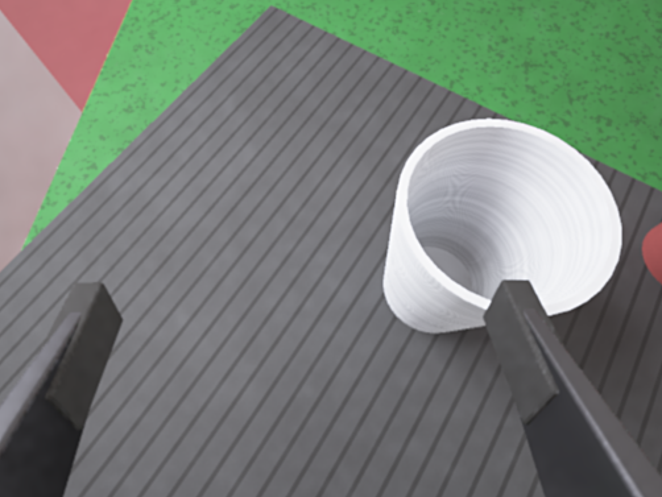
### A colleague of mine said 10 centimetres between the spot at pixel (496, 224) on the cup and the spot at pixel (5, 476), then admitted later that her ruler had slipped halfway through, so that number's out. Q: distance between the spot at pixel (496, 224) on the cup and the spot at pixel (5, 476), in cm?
about 19.6 centimetres

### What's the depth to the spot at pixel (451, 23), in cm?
about 31.5 centimetres

